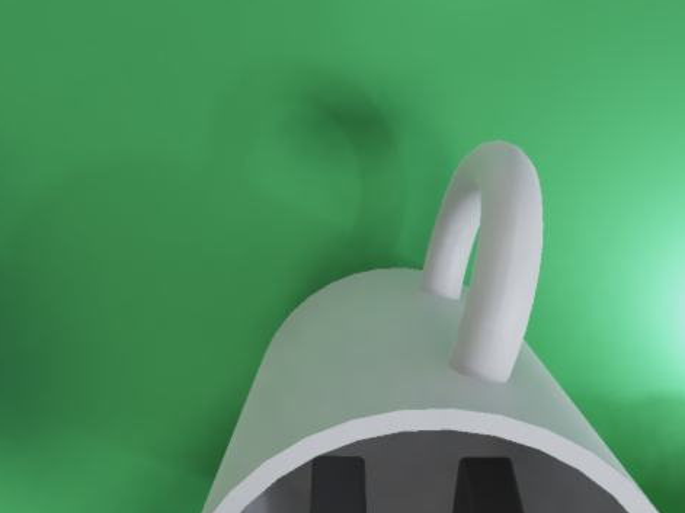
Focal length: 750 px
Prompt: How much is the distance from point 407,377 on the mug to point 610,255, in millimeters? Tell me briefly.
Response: Around 106 mm, point to point.

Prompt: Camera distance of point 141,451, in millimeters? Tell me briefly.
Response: It's roughly 211 mm from the lens.

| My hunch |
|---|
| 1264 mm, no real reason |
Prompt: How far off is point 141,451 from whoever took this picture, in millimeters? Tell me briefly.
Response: The camera is 211 mm from point 141,451.

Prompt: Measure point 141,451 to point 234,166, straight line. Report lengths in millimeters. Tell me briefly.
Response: It's about 85 mm.

